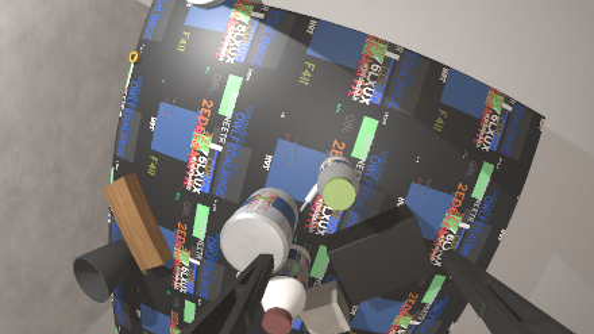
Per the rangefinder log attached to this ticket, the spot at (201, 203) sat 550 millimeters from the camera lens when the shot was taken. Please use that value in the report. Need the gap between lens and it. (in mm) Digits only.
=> 550
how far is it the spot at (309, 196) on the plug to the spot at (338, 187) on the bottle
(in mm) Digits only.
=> 162
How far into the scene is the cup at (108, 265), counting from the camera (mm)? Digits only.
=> 491
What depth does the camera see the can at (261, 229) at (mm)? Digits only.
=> 382
